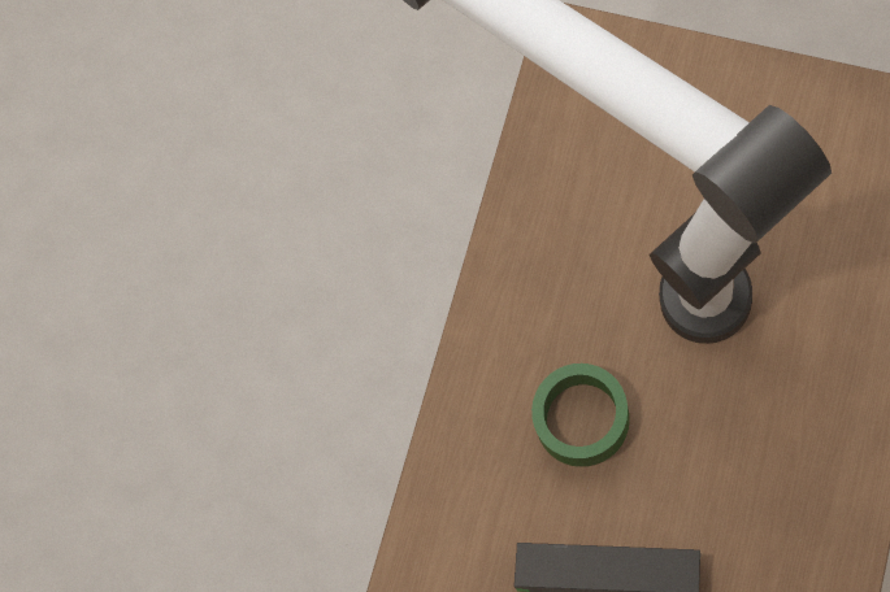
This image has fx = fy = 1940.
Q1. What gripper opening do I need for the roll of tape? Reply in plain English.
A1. I'd say 0.1 m.

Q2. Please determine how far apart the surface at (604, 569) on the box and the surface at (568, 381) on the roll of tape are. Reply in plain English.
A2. 0.2 m

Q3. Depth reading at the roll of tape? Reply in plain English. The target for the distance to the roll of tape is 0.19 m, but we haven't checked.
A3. About 2.06 m from the camera.

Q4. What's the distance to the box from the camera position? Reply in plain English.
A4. Roughly 1.98 m.

